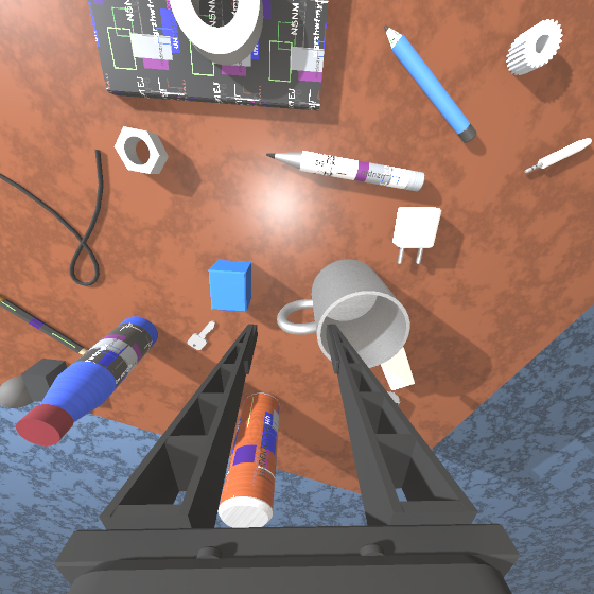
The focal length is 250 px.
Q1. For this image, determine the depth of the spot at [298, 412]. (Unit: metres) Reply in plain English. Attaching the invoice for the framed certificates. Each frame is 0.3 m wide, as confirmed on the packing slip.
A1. The range from the camera to the spot at [298, 412] is 0.37 m.

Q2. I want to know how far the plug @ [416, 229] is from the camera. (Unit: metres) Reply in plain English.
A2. The camera is separated from the plug @ [416, 229] by 0.234 m.

